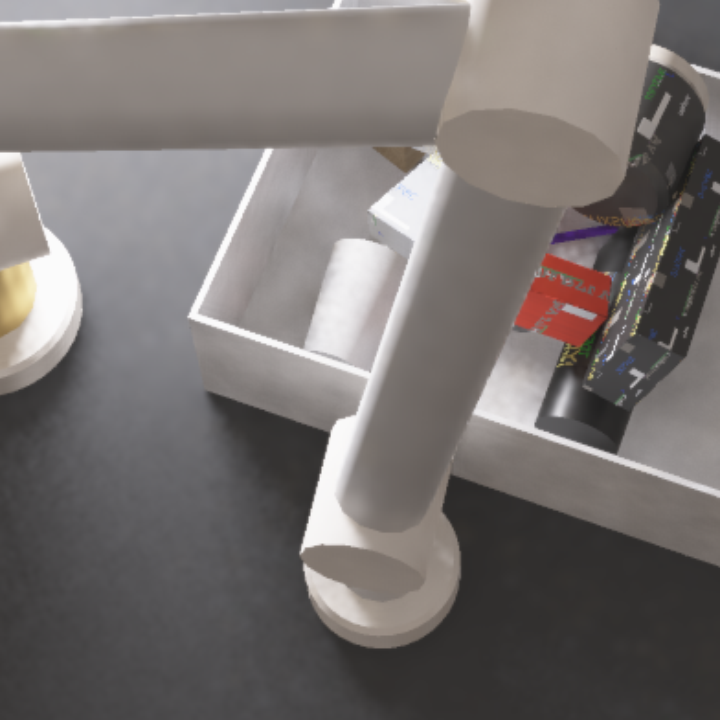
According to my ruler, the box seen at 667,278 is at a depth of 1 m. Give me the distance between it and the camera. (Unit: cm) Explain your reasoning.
Distance ≈ 100.0 cm, as given
Answer: 100.0 cm
